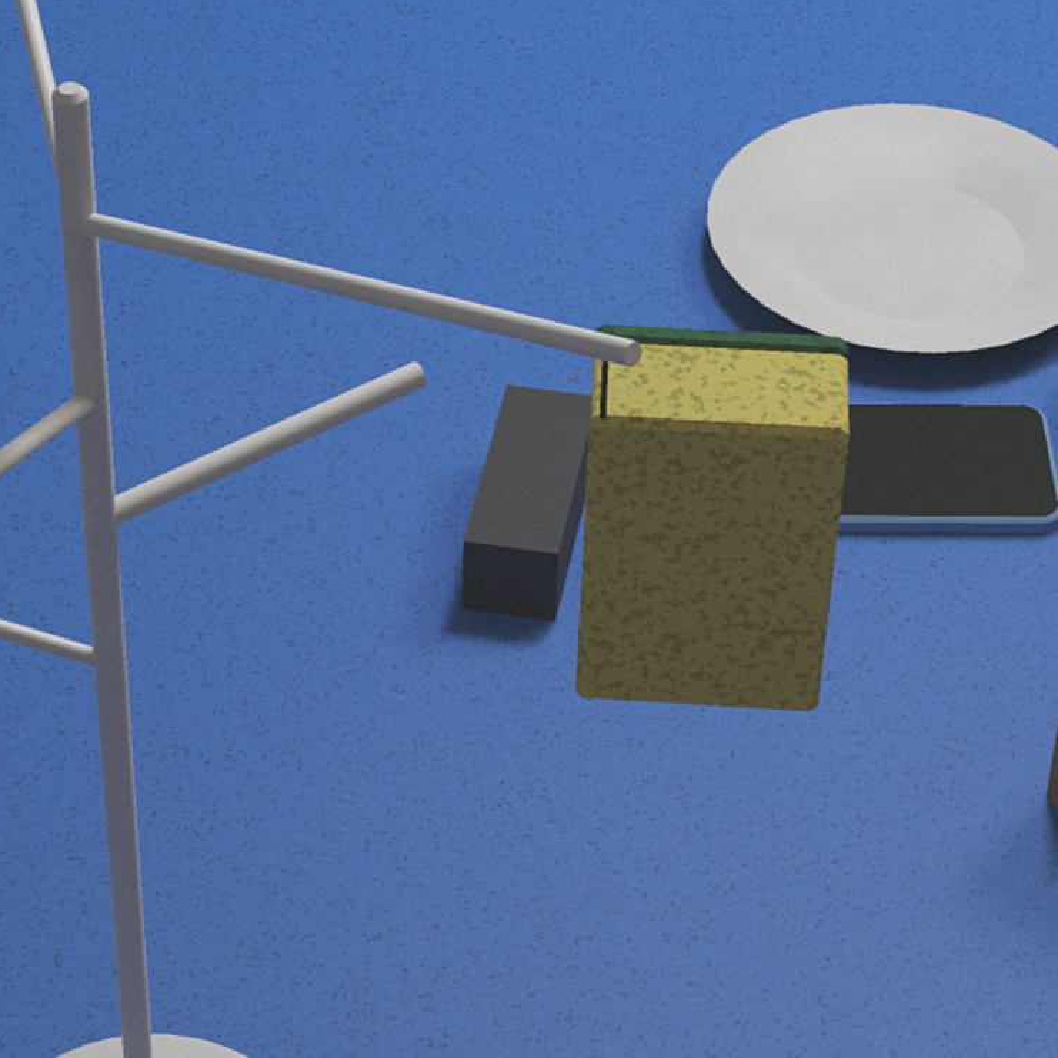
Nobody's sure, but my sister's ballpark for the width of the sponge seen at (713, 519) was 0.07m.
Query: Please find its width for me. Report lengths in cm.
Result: Around 6.1cm
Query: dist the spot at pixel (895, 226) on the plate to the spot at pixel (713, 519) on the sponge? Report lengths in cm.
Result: Around 78.3cm
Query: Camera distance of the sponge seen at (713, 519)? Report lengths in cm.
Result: Around 91.9cm
